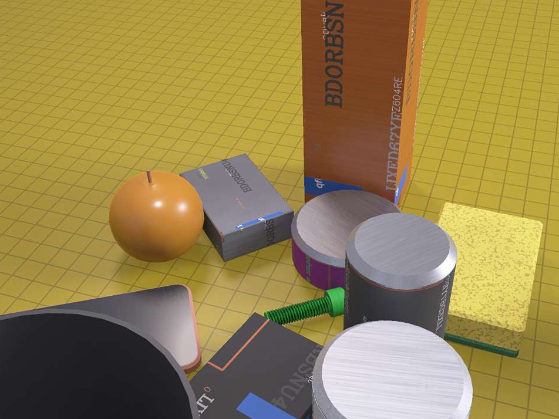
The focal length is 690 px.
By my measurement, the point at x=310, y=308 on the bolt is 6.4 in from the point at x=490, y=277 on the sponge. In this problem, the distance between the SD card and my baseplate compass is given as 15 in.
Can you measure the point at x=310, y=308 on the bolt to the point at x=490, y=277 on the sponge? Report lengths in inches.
6.4 in
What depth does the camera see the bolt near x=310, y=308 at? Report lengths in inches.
24.6 in
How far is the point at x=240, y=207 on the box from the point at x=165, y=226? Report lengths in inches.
3.6 in
